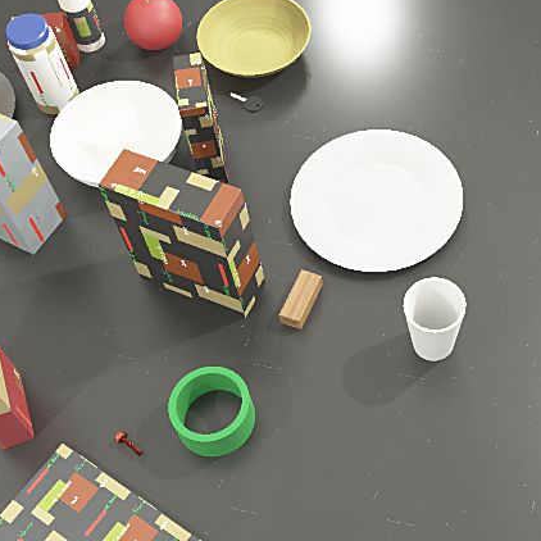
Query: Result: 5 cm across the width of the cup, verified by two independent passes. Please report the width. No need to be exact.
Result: 5 cm.
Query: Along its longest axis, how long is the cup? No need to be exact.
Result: 8 cm.
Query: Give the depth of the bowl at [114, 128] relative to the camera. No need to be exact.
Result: 107 cm.
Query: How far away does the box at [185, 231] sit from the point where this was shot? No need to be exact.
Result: 85 cm.
